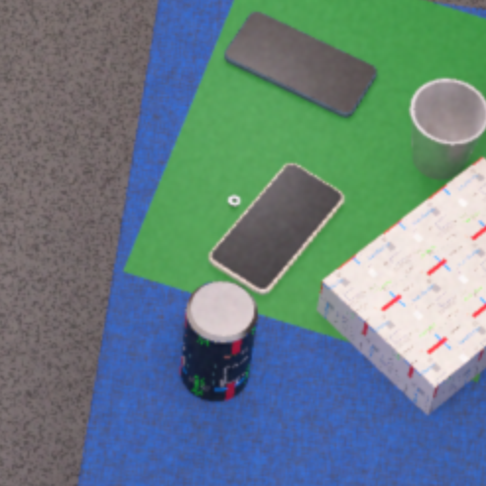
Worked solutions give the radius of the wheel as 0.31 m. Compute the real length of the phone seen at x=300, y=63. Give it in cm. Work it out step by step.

Distance from the camera ≈ 267.0 cm
Edge pixels: (236, 33), (362, 93)
Size in pixels = √((362 − 236)² + (93 − 33)²) = 140 px
Focal length ≈ 2600 px
Physical size = distance from the camera × size in pixels / focal length = 267.0 × 140 / 2600 = 14.4 cm
